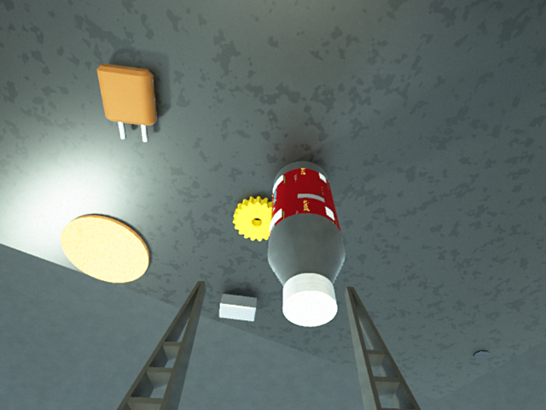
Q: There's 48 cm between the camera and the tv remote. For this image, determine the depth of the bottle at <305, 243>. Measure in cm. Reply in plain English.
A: Depth: 18.3 cm.
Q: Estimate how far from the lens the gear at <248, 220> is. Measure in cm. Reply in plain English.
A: I'd estimate 29.7 cm.
